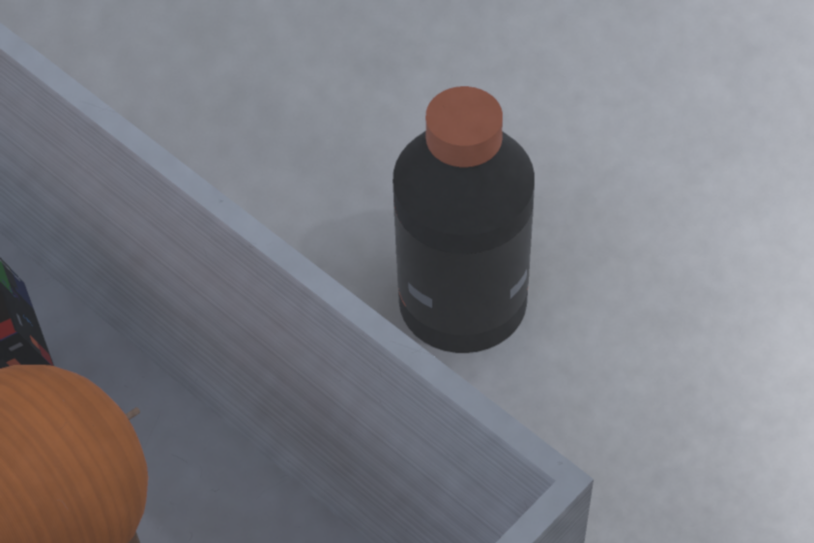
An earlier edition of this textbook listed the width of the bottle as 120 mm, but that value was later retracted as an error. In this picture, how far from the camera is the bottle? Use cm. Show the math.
Physical size ≈ 5.6 cm
Edge pixels: (394, 219), (532, 219)
Size in pixels = 532 - 394 = 138 px
Focal length ≈ 1660 px
Distance from the camera = focal length × physical size / size in pixels = 1660 × 5.6 / 138 = 67.4 cm
